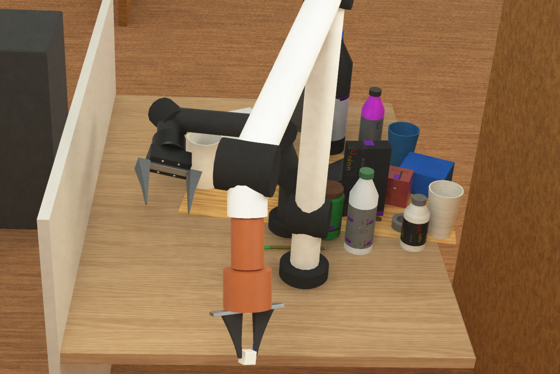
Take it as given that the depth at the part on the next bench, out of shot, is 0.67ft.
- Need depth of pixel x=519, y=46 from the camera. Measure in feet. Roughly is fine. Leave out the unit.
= 8
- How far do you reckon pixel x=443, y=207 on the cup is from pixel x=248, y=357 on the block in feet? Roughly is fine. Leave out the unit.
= 3
